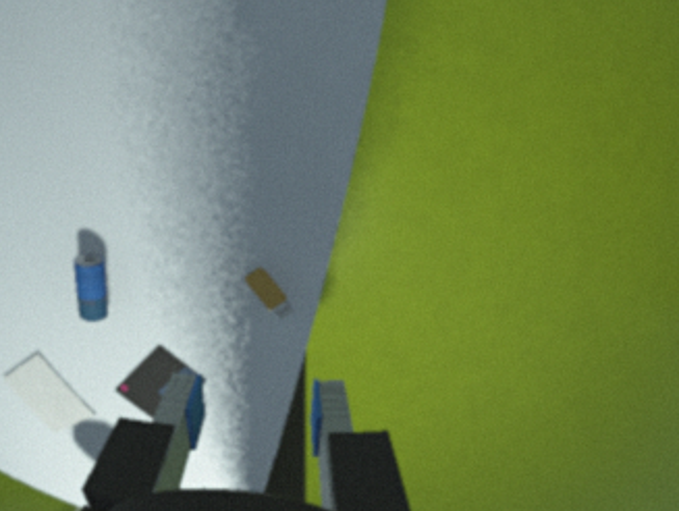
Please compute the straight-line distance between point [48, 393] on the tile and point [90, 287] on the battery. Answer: About 7.1 inches
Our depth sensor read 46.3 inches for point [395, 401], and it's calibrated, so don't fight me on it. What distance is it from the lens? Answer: 46.3 inches
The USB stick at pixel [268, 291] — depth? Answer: About 11.6 inches
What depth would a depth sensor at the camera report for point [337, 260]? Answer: About 38.9 inches
